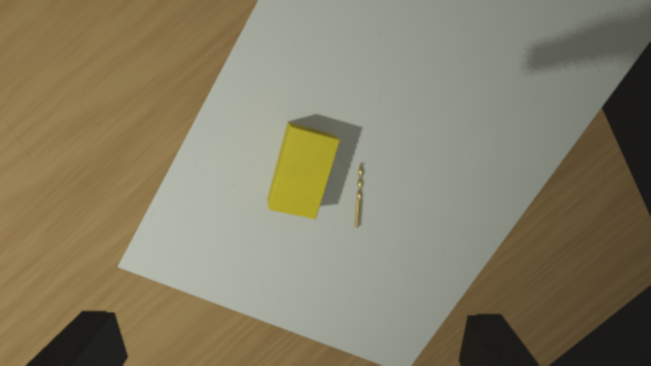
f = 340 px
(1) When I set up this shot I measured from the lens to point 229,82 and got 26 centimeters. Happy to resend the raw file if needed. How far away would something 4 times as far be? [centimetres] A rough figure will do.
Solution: 104
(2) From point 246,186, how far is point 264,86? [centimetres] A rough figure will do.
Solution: 8
